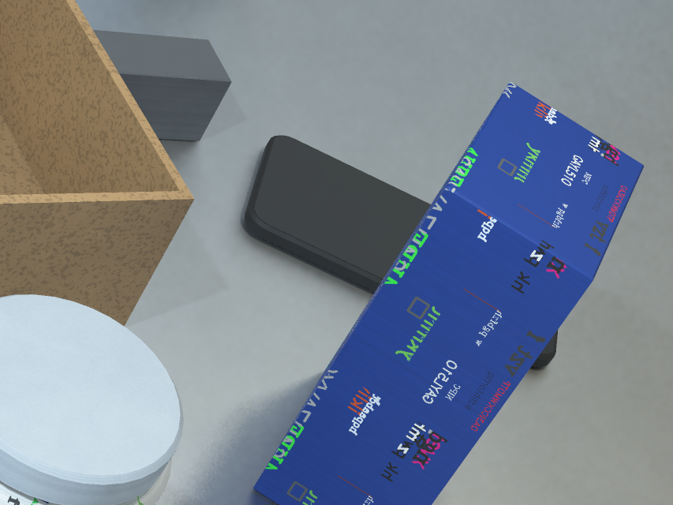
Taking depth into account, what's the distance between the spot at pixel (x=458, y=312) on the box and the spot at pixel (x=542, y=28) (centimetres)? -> ~48.4 cm.
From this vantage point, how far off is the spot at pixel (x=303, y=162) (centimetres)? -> ~103.3 cm.
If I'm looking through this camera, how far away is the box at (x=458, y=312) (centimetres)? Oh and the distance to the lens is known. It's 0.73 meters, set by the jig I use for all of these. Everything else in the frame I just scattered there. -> 73 cm.
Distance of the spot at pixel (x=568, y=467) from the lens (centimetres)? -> ~88.8 cm.
